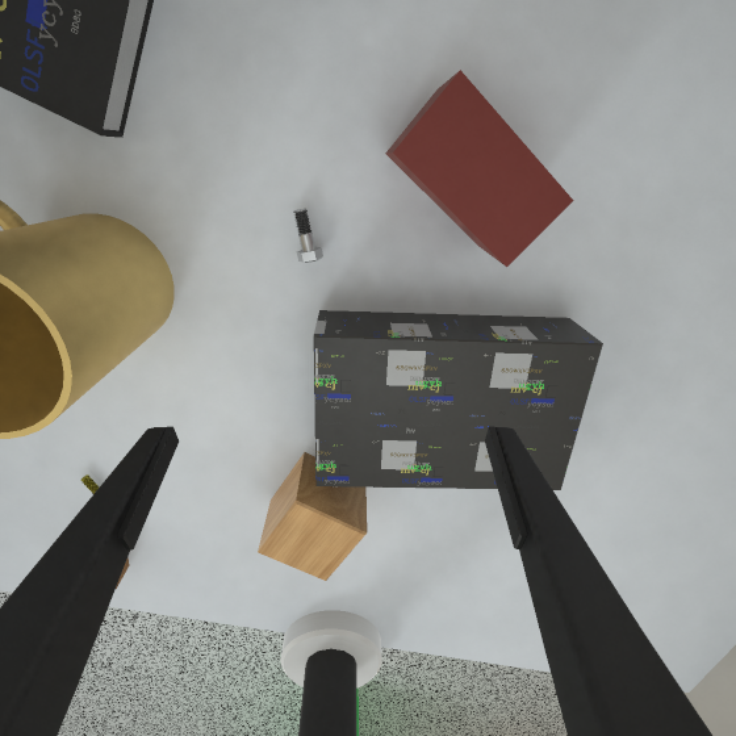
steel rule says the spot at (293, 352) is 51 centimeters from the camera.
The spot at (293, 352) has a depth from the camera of 51 centimeters.
